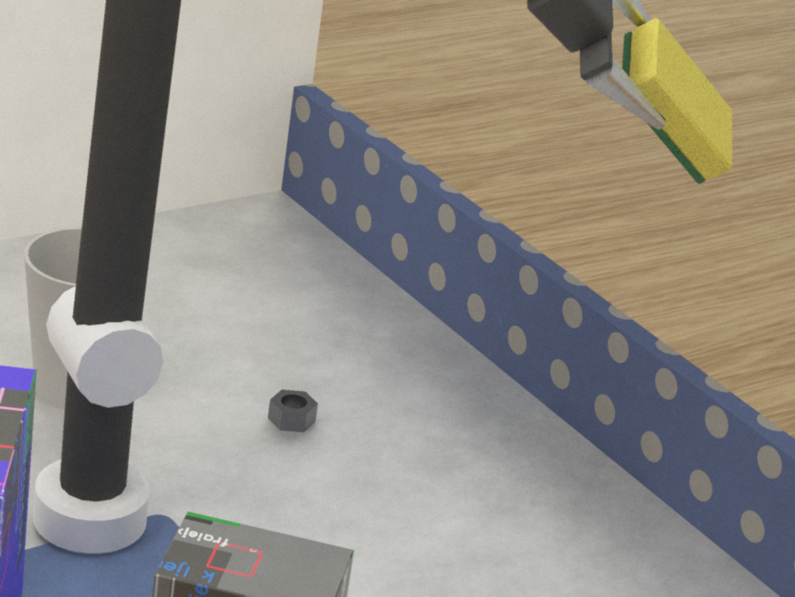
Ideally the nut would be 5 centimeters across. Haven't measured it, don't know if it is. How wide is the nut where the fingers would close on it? 4 centimeters
